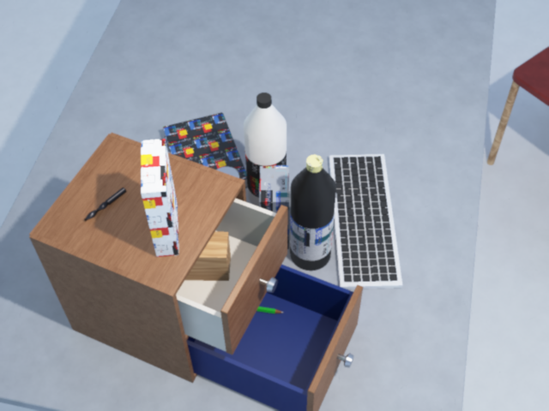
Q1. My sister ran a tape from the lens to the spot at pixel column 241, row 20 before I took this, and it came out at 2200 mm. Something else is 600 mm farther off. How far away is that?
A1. Going by the figure you gave, it's 2800 mm.

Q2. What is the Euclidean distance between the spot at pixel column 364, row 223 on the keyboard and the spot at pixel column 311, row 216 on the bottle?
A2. It comes to 256 mm.

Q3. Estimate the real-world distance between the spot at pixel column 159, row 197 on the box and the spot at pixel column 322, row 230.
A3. 487 mm

